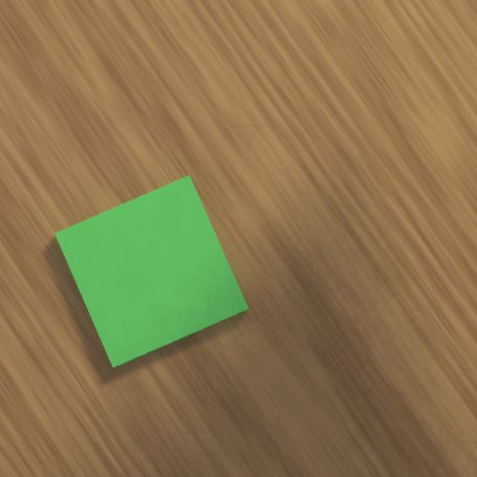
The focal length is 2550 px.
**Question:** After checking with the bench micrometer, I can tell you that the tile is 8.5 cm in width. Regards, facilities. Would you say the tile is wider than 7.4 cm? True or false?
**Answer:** True.

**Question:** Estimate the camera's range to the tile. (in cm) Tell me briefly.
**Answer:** The depth is 147.9 cm.

